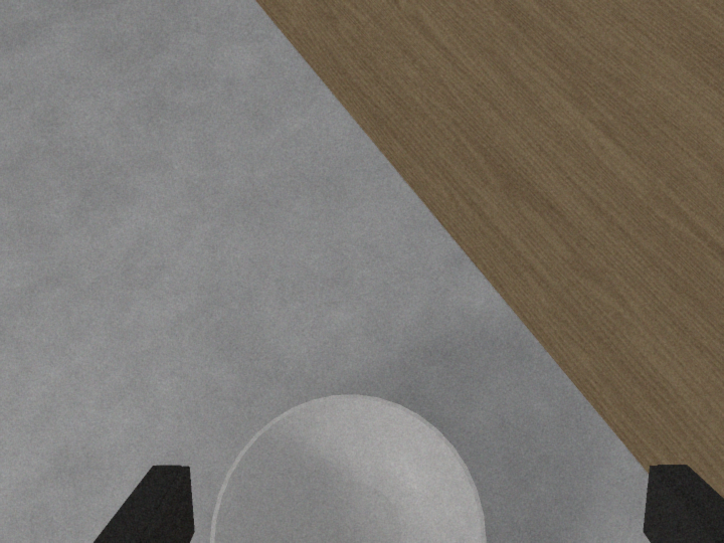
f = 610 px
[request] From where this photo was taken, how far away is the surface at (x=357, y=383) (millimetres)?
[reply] The surface at (x=357, y=383) sits about 501 millimeters away.
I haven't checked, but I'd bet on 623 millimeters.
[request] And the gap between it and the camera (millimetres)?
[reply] The depth is 501 millimeters.
